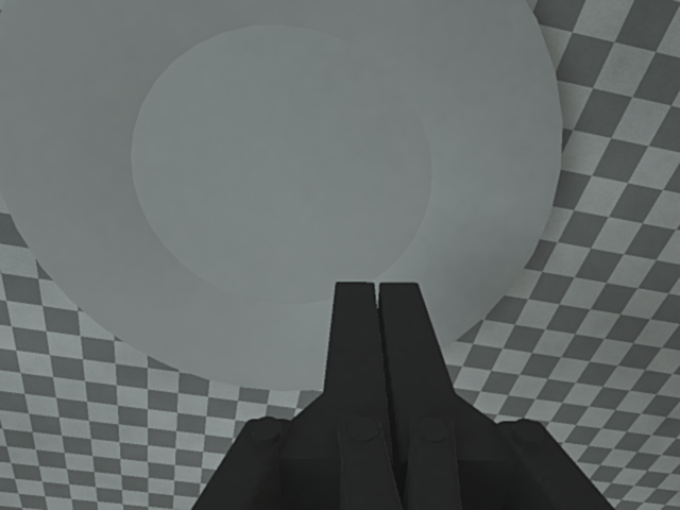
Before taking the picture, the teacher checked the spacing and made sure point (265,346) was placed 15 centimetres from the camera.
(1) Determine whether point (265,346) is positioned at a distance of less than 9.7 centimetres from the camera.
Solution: No
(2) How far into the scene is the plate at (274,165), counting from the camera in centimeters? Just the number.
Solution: 12.4
